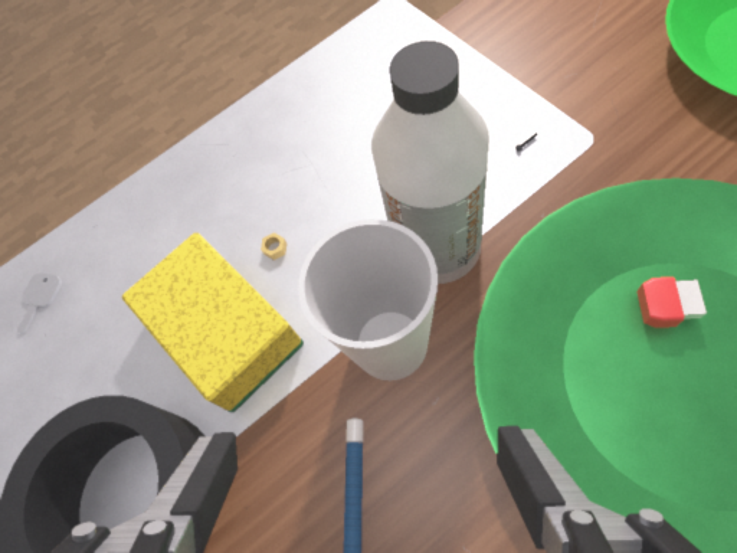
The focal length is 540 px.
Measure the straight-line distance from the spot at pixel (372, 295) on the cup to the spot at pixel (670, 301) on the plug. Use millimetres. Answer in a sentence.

I'd say 174 mm.

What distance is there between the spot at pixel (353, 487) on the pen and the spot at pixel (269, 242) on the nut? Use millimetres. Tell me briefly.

Straight line: 178 mm.

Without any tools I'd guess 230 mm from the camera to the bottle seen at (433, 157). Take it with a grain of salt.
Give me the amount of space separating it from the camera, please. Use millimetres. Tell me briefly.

Depth: 251 mm.

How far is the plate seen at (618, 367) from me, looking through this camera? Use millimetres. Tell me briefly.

Approximately 319 mm.

